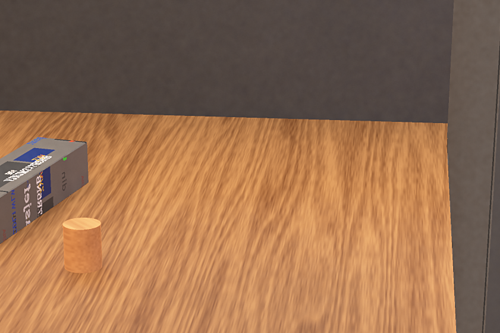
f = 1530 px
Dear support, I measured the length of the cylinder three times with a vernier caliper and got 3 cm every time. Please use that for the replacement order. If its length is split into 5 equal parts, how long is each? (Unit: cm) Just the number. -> 0.6
